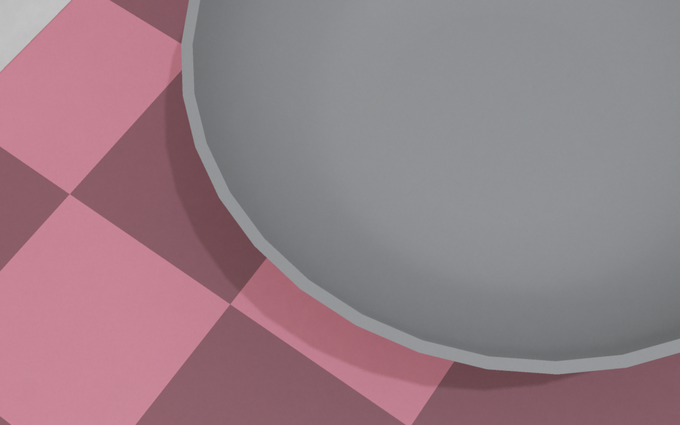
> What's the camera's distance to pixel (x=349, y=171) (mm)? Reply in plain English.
Pixel (x=349, y=171) has a depth from the camera of 279 millimetres.
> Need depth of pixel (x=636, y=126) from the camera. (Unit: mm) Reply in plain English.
The range from the camera to pixel (x=636, y=126) is 285 millimetres.
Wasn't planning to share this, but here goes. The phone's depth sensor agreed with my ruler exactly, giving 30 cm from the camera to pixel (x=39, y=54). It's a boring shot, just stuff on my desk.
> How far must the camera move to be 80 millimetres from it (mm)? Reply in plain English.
It works out to 220 millimetres.
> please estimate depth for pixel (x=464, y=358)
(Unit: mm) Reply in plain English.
The z-distance from the camera to pixel (x=464, y=358) is 214 millimetres.
